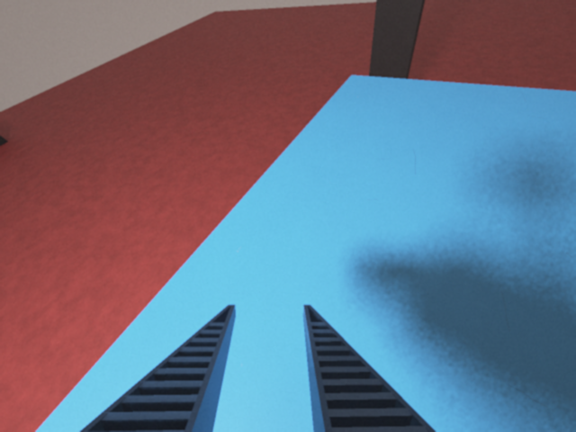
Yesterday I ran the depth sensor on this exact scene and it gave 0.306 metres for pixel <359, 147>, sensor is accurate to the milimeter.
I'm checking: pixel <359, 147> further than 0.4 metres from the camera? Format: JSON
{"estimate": false}
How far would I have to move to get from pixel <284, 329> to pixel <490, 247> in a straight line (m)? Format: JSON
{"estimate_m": 0.181}
